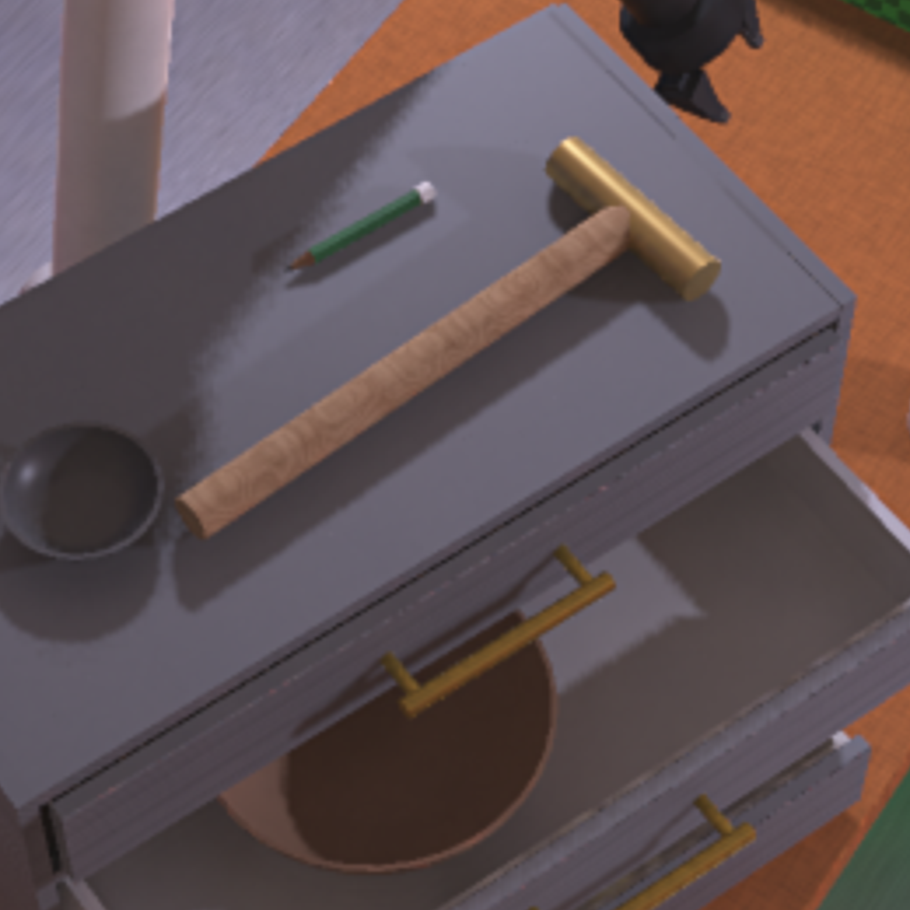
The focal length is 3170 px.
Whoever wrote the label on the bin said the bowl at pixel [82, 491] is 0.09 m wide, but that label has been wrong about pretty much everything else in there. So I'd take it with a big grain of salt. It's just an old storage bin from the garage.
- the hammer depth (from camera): 1.63 m
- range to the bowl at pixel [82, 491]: 1.6 m
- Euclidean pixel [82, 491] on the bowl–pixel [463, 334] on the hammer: 0.21 m
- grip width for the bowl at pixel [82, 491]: 0.08 m
